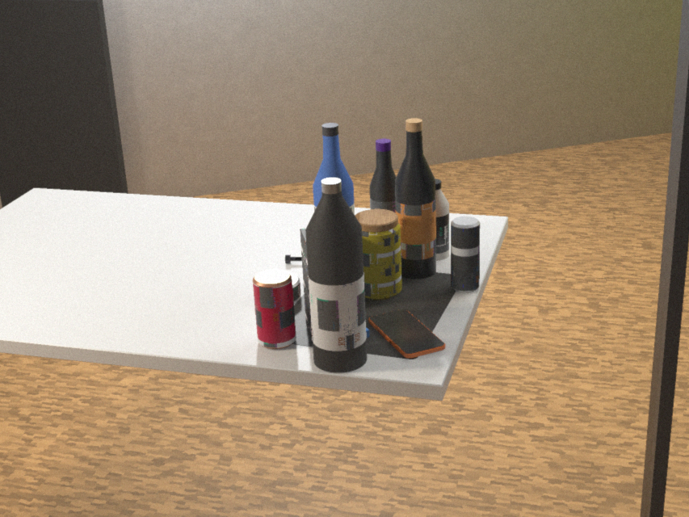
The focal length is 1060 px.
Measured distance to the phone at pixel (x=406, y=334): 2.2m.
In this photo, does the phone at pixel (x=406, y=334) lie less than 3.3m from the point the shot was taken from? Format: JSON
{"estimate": true}
